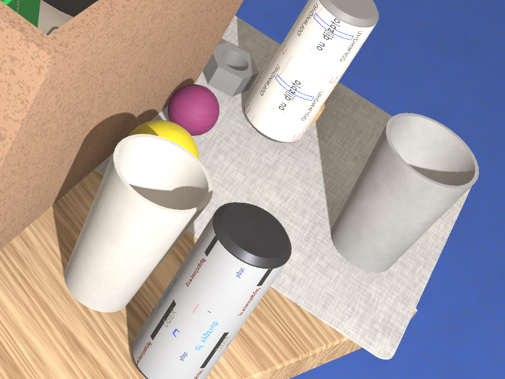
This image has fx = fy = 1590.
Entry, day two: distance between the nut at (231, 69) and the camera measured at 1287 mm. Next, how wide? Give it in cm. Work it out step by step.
Distance = 128.7 cm (your figure)
Edges: (209, 58), (252, 81)
Apparent span = √((252 − 209)² + (81 − 58)²) = 49 px
Real span = distance × apparent span / focal length = 128.7 × 49 / 1590 = 4.0 cm
